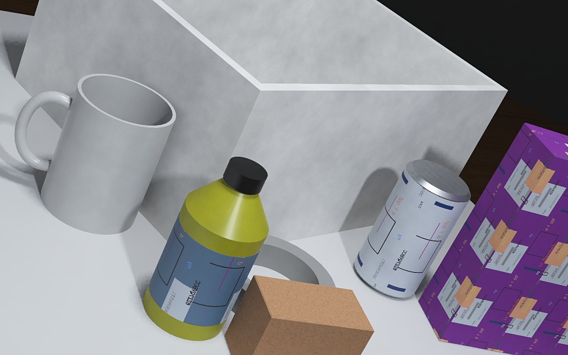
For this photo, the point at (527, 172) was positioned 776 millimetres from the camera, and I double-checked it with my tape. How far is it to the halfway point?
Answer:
388 millimetres.
